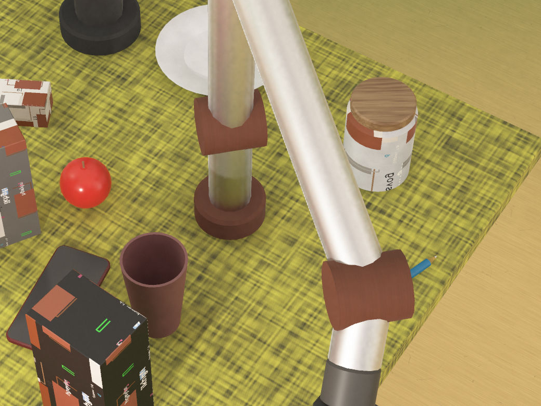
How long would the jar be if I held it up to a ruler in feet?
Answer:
0.5 ft
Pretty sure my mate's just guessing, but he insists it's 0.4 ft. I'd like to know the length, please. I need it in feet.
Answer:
0.5 ft
